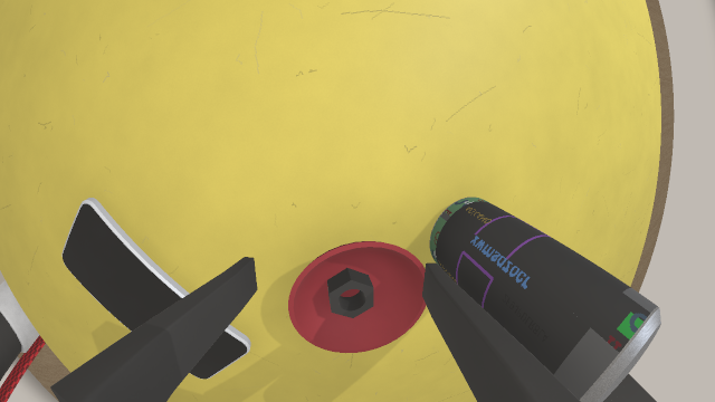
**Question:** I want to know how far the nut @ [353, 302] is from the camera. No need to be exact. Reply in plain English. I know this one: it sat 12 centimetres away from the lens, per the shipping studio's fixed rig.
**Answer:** It's 12 centimetres away.

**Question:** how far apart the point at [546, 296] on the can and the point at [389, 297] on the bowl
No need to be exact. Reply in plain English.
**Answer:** It comes to 8 centimetres.

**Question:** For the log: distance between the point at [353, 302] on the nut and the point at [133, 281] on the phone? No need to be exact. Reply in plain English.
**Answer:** I get 11 centimetres.

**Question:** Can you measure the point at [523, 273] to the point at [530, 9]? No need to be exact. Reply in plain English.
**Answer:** I get 13 centimetres.

